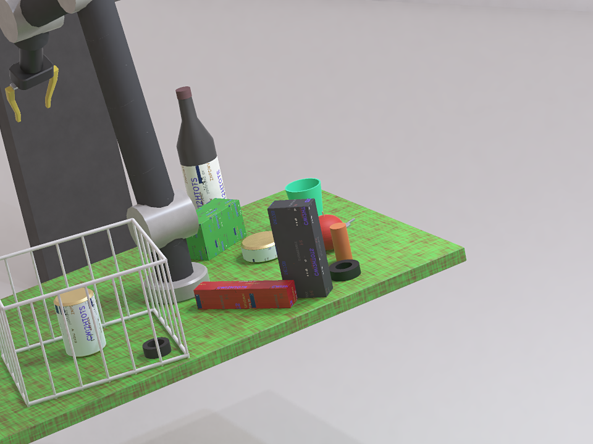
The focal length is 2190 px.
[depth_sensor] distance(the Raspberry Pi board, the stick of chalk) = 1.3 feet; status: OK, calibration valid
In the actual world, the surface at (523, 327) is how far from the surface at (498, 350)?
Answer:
about 0.4 feet
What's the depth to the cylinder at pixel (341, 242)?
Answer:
about 13.5 feet
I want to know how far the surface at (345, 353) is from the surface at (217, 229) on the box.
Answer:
about 3.5 feet
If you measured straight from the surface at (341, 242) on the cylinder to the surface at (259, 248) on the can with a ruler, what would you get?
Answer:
about 0.6 feet
